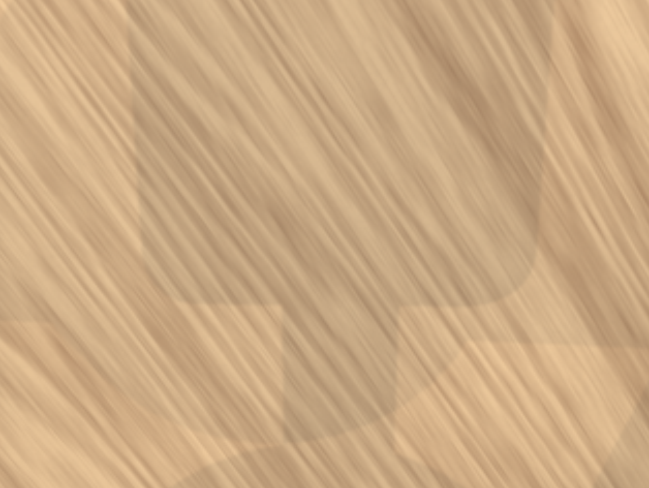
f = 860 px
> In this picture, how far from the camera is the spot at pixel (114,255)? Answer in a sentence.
I'd say 12.3 cm.
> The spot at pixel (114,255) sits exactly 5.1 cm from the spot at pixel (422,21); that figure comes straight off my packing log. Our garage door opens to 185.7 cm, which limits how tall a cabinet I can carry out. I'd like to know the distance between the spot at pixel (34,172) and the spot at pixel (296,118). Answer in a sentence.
I get 3.5 cm.
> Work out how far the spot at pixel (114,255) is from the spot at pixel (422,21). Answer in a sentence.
It comes to 5.1 cm.
